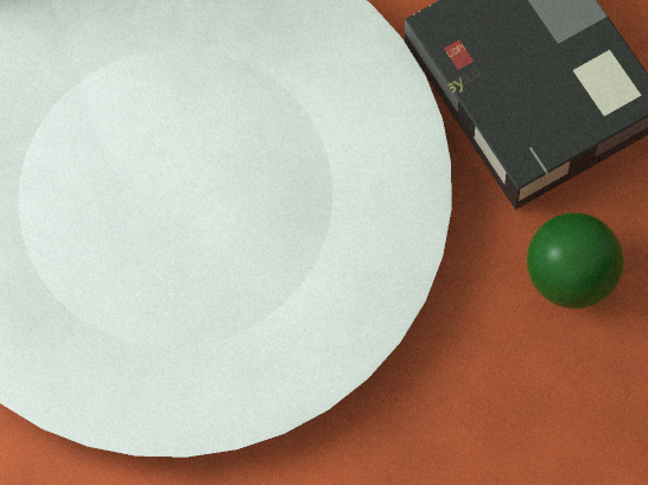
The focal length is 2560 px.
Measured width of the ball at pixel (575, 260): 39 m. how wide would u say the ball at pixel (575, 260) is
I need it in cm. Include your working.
39 m can't be right, so I'll go by the picture.
Distance ≈ 105.0 cm
Endpoints: (540, 226), (608, 294)
Size in pixels = √((608 − 540)² + (294 − 226)²) = 96 px
Actual size = distance × size in pixels / focal length = 105.0 × 96 / 2560 = 3.9 cm
